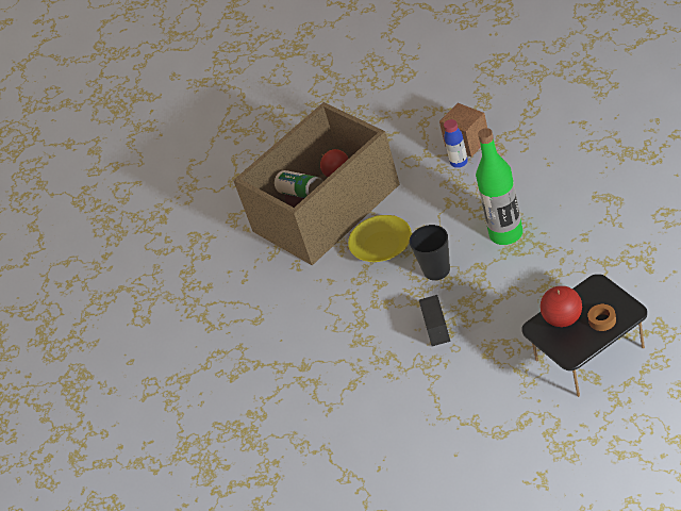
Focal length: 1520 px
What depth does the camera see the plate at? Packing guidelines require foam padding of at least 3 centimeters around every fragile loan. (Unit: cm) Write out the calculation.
Physical size ≈ 13.6 cm
Opposite edges: (349, 238), (409, 238)
Apparent size = 409 − 349 = 60 px
Distance = focal length × physical size / apparent size = 1520 × 13.6 / 60 = 344.5 cm
